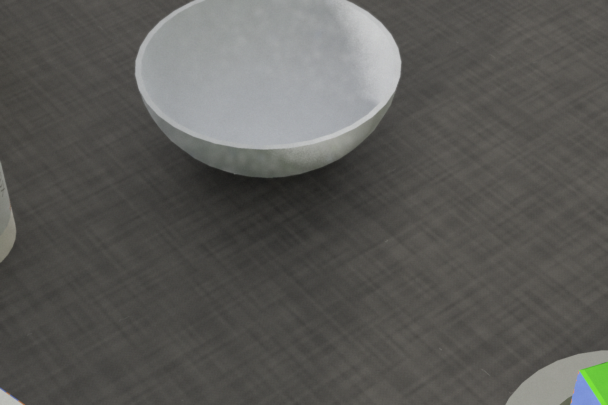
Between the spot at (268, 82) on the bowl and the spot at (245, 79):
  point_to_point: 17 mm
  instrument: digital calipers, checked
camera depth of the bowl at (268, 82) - 925 mm
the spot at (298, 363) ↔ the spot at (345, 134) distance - 155 mm
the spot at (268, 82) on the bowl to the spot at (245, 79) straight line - 17 mm
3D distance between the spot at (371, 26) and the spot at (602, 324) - 275 mm
